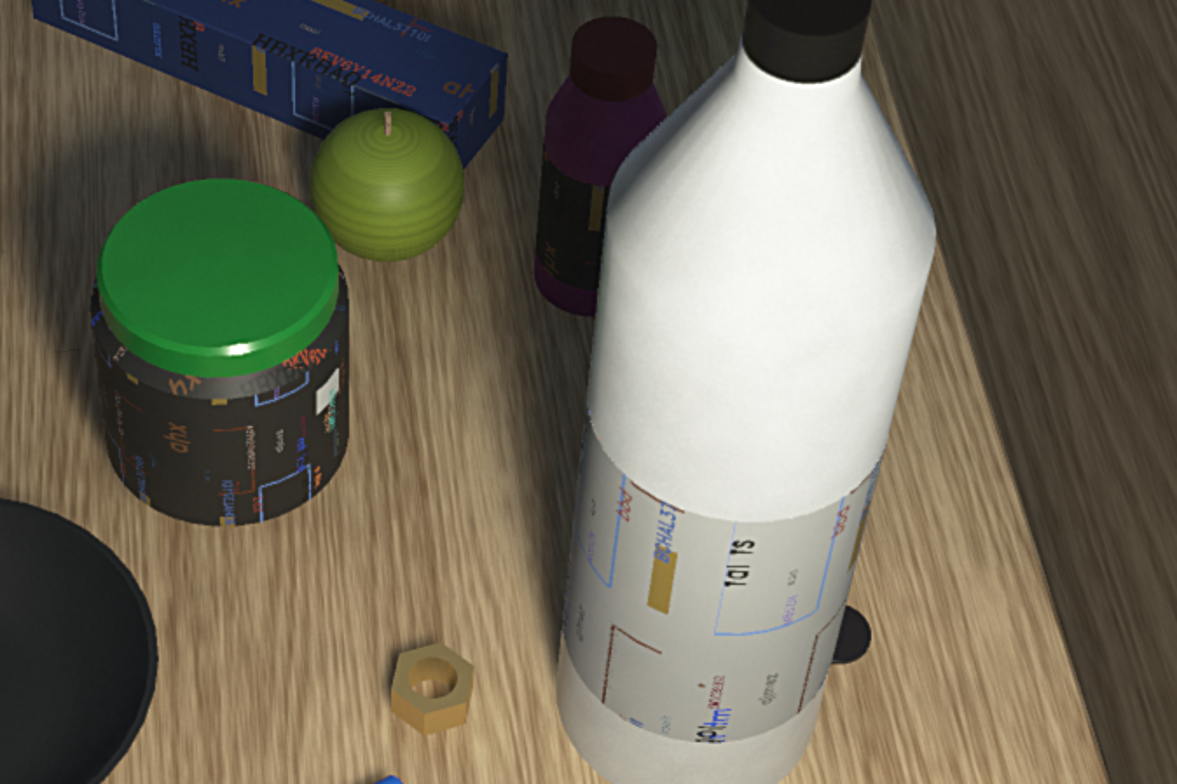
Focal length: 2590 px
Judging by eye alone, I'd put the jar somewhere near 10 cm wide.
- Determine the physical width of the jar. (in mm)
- around 86 millimeters
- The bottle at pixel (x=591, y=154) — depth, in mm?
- around 925 millimeters
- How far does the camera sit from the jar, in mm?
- around 853 millimeters
